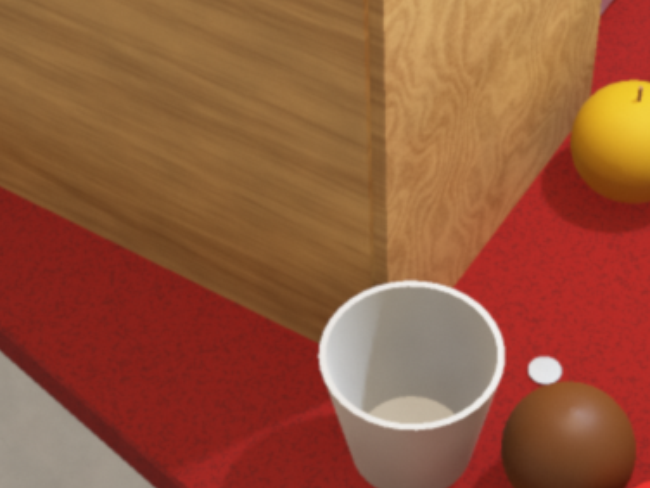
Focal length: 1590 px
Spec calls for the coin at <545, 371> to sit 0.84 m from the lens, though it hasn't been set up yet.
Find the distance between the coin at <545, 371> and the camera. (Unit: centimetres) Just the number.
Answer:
86.2
